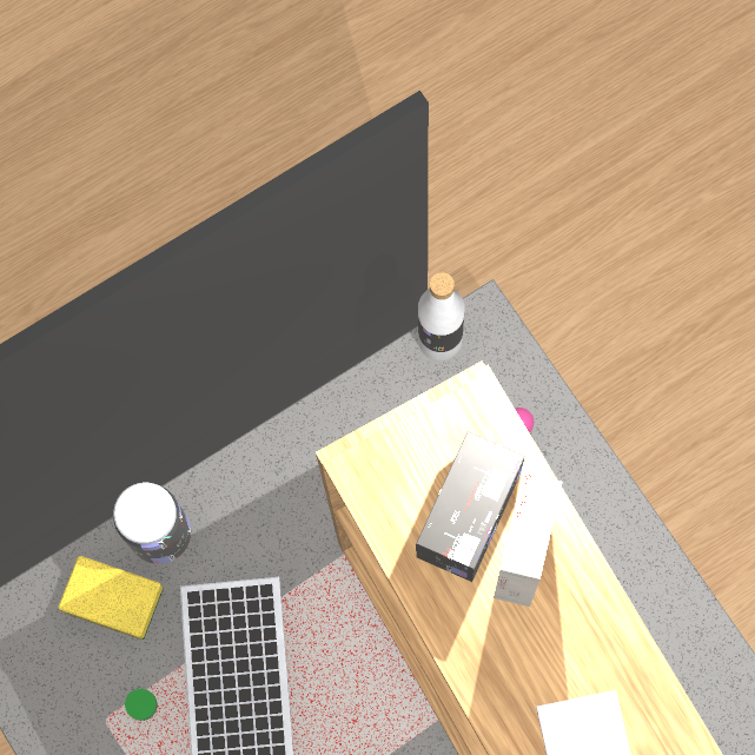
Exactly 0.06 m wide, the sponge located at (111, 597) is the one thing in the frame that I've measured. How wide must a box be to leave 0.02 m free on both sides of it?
0.1 m
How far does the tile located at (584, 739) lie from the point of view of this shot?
about 1.43 m
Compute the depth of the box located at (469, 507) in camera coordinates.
about 1.42 m
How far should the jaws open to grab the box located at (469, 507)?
about 0.05 m
